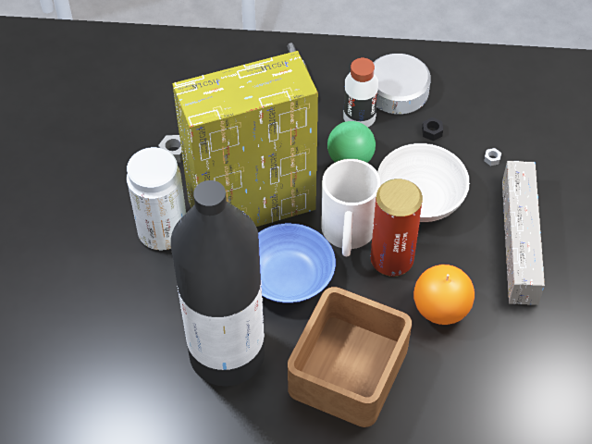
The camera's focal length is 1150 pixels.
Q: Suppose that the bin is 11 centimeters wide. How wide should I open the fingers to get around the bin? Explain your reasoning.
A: True size = 11.0 cm (from the question)
There's nothing to calculate: the width is 11.0 cm.
